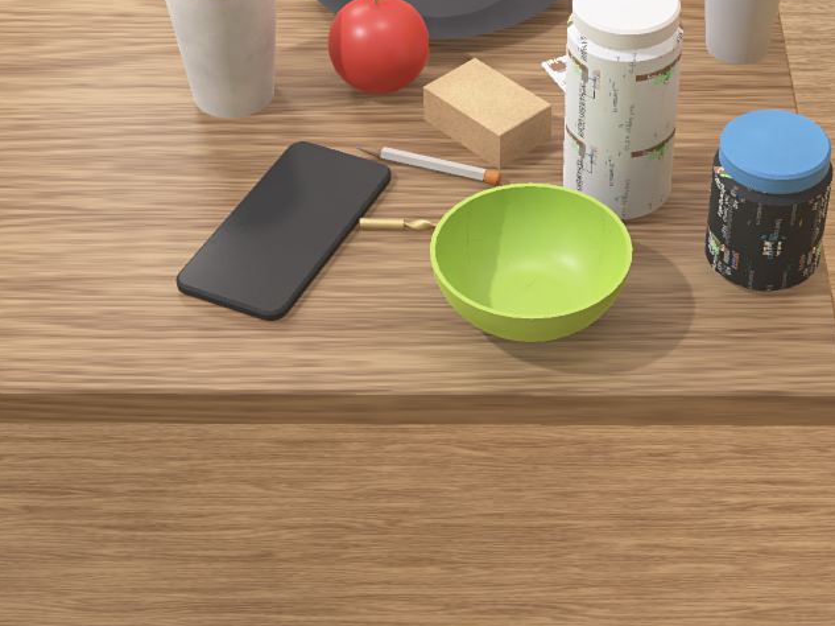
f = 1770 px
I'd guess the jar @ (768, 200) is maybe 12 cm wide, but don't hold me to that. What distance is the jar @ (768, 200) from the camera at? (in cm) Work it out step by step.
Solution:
Actual size ≈ 7.1 cm
Endpoints: (710, 193), (827, 207)
Apparent size = √((827 - 710)² + (207 - 193)²) = 118 px
Distance = focal length · actual size / apparent size = 1770 · 7.1 / 118 = 106.5 cm
